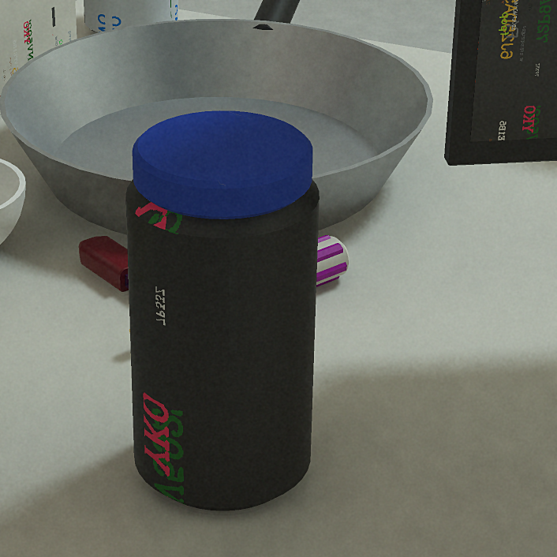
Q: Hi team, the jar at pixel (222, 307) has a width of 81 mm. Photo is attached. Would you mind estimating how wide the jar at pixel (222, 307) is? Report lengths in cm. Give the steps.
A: Real size ≈ 8.1 cm (as stated)
There's nothing to calculate: the width is 8.1 cm.
